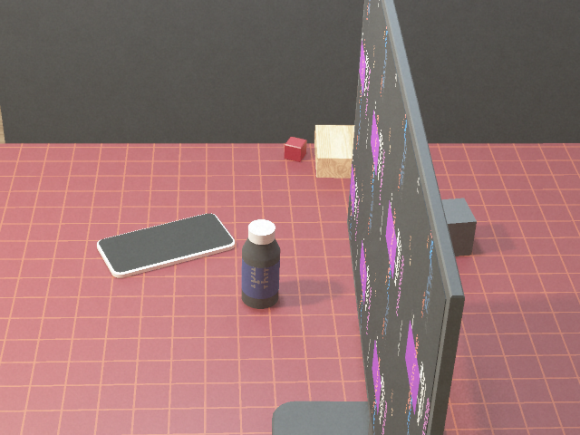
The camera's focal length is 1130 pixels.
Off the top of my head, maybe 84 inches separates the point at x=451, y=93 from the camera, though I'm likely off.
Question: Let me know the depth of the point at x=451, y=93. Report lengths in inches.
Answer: Approximately 75.4 inches.

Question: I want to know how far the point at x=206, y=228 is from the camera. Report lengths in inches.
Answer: Approximately 55.5 inches.

